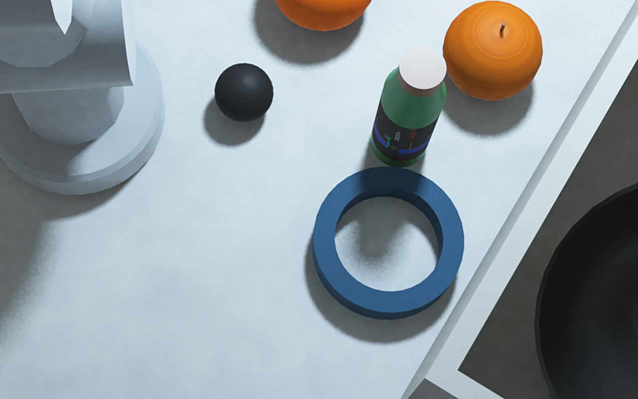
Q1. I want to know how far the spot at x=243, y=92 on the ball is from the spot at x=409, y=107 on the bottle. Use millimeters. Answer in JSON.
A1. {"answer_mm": 131}

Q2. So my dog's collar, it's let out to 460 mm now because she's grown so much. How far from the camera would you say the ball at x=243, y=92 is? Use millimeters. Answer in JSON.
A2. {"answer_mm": 856}

